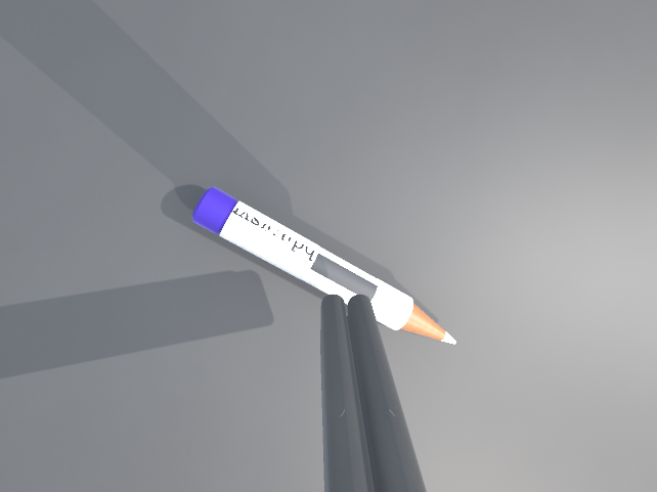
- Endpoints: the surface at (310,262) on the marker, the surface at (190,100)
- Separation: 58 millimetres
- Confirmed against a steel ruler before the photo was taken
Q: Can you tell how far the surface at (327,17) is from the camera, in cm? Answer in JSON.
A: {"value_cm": 11.7}
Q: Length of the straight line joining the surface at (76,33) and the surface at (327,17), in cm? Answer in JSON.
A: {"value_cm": 7.1}
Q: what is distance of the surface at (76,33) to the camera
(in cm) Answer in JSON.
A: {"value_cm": 10.5}
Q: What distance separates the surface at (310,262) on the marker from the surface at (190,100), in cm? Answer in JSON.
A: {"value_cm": 5.8}
